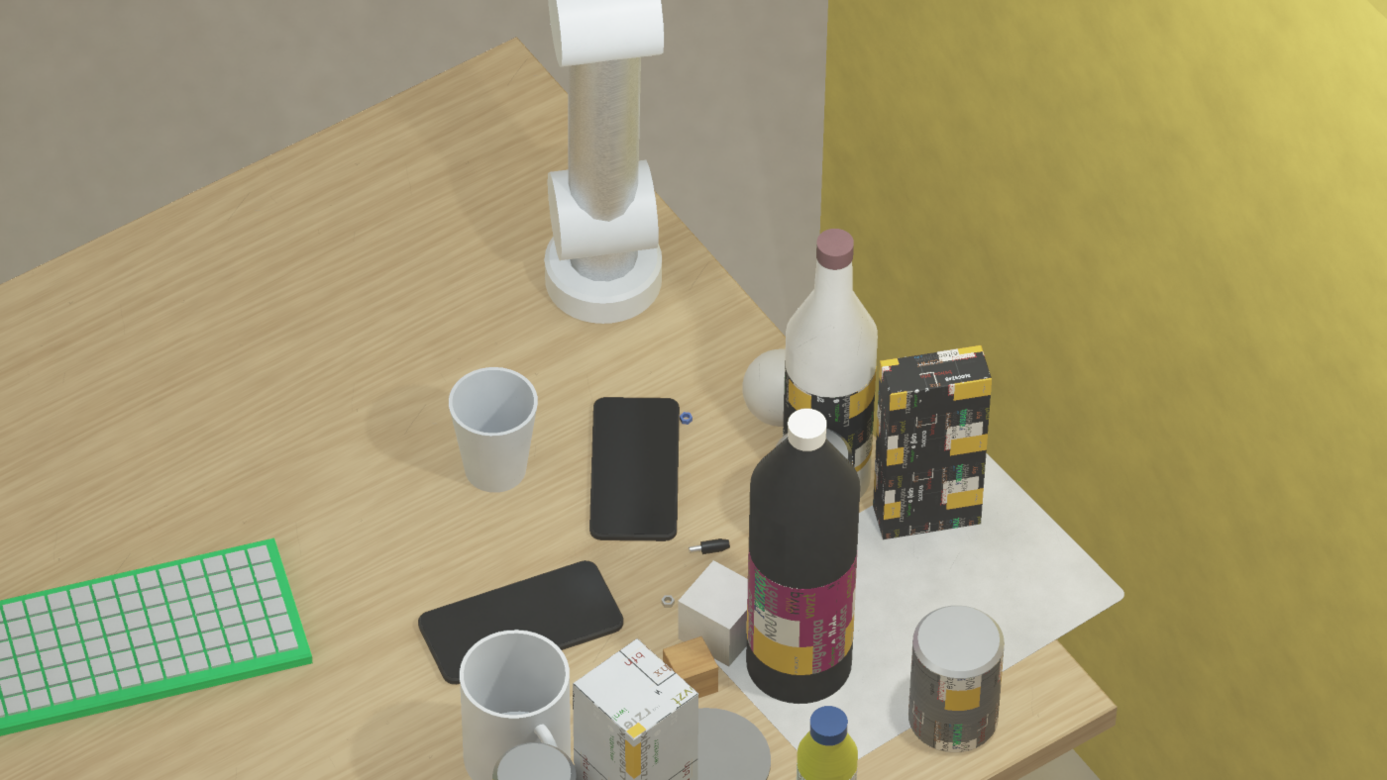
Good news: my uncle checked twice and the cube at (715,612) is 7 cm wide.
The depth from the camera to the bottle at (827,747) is 519 cm.
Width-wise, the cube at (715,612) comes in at 7 cm.
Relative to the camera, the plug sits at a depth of 552 cm.
